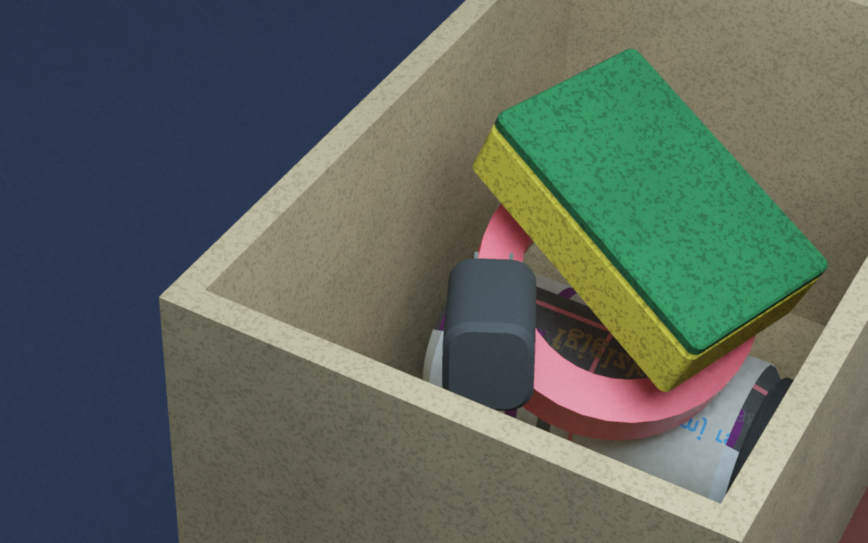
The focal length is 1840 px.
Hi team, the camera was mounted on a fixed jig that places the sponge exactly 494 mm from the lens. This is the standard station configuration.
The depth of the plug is 467 mm.
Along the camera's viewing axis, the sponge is 494 mm out.
